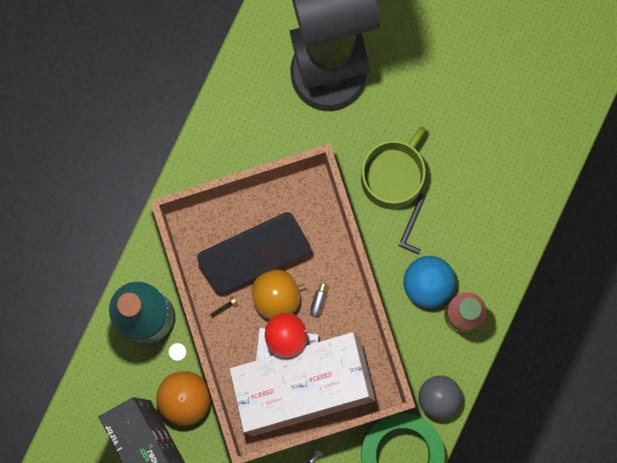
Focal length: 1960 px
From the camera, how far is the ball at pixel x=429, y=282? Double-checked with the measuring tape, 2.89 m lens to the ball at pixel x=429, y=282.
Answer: 2.89 m
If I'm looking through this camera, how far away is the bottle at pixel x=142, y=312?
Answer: 2.69 m
